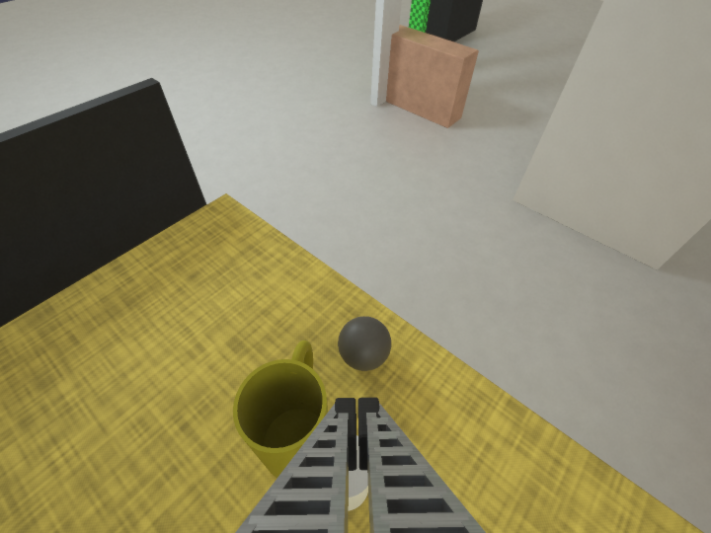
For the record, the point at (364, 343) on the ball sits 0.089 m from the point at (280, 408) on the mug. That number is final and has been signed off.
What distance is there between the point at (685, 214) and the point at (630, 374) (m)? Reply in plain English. 0.513 m
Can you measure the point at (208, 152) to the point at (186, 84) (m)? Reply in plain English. 0.677 m
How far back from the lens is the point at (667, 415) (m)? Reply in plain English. The depth is 0.961 m.
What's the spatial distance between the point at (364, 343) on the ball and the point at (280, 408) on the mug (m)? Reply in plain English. I get 0.089 m.
